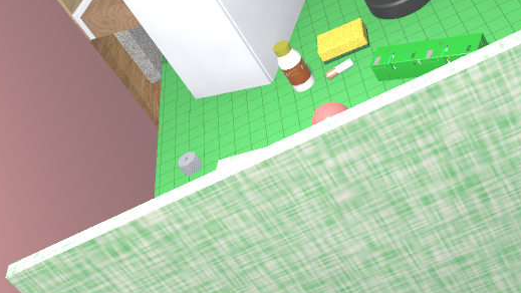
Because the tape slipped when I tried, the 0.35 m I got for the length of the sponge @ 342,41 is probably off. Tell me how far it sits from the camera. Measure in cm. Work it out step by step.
True size ~ 9.4 cm
Opposite edges: (317, 51), (366, 31)
Size in pixels = sqrt((366 - 317)**2 + (51 - 31)**2) = 53 px
Focal length ~ 810 px
Distance from the camera = focal length * true size / size in pixels = 810 * 9.4 / 53 = 143.7 cm
